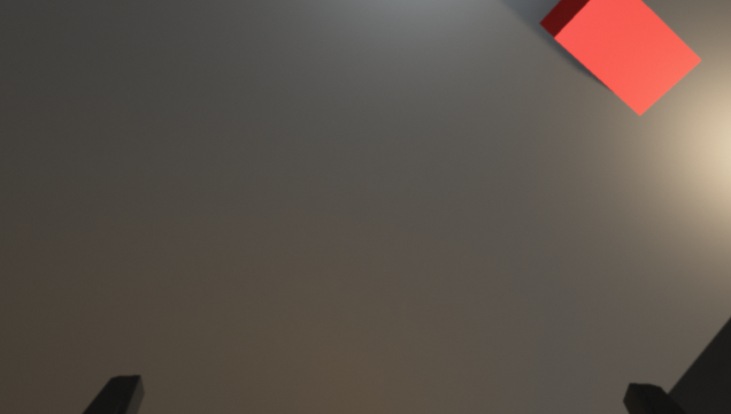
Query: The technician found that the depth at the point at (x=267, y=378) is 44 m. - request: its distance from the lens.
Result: About 44 centimetres, going by the photo. Is 44 m a typo?
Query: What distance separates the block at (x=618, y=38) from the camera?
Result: 29.3 centimetres
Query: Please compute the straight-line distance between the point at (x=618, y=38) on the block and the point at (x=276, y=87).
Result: 17 centimetres
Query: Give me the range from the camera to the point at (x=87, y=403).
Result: 45 centimetres
